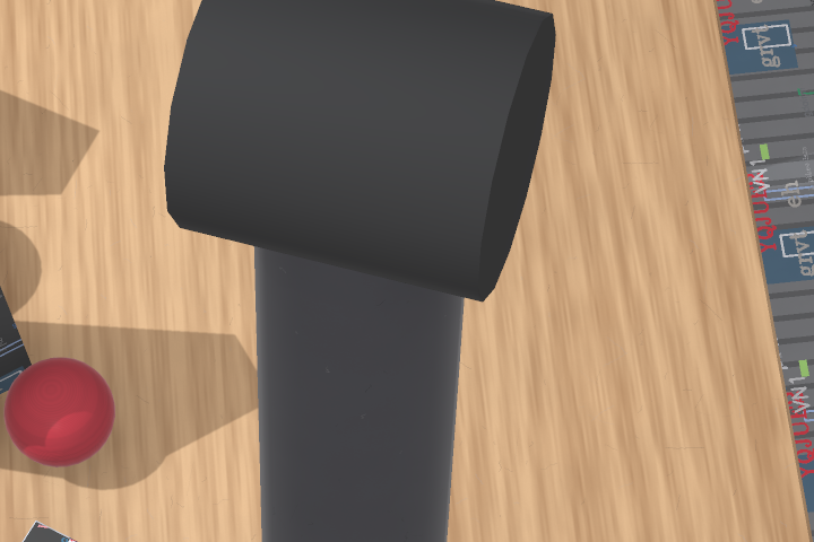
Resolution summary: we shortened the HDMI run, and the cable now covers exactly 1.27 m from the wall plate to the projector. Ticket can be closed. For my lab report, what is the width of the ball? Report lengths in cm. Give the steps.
Distance from the camera ≈ 134.1 cm
Edges: (10, 436), (109, 387)
Span in pixels = √((109 - 10)² + (436 - 387)²) = 110 px
Focal length ≈ 2620 px
Actual span = distance from the camera · span in pixels / focal length = 134.1 · 110 / 2620 = 5.6 cm
